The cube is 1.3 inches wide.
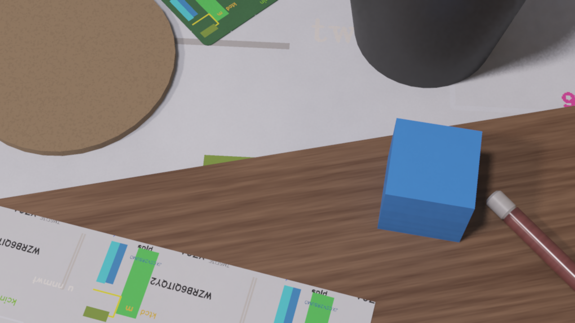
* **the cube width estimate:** 1.3 inches
